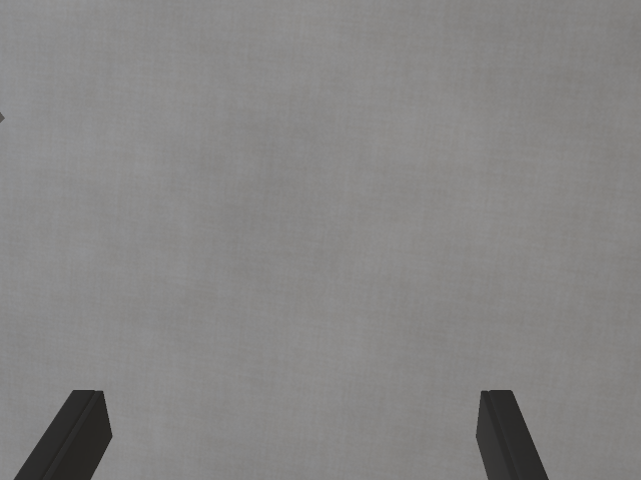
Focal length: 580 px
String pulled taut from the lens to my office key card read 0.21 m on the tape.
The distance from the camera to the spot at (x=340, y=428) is 0.176 m.
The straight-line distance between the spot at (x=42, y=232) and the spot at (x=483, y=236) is 0.134 m.
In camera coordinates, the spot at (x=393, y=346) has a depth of 0.169 m.
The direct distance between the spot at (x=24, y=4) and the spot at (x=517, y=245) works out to 0.159 m.
